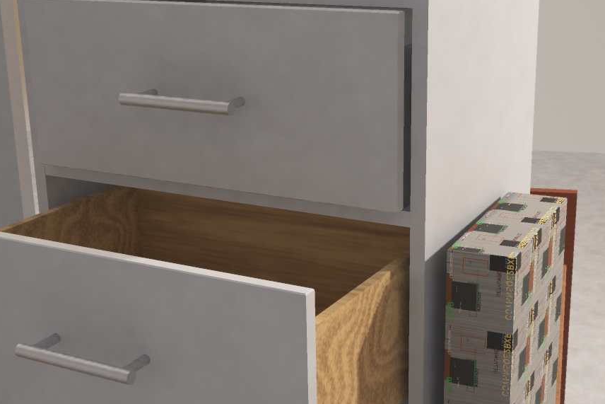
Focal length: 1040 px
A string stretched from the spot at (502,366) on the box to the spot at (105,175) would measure 399 mm.
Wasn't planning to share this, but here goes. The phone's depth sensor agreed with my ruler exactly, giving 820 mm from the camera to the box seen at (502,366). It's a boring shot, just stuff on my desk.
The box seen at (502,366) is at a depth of 820 mm.
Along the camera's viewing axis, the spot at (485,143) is 912 mm out.
